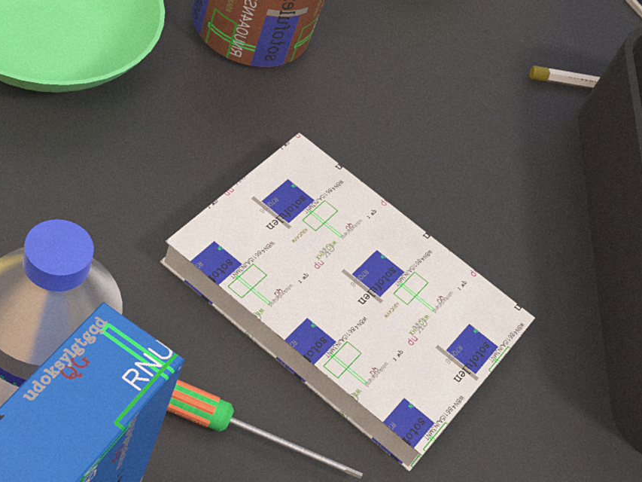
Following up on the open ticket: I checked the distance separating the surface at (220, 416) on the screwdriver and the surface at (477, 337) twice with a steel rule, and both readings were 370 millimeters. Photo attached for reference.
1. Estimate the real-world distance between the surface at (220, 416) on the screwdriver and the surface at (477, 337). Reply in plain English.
Going straight from the surface at (220, 416) on the screwdriver to the surface at (477, 337) covers 370 millimeters.
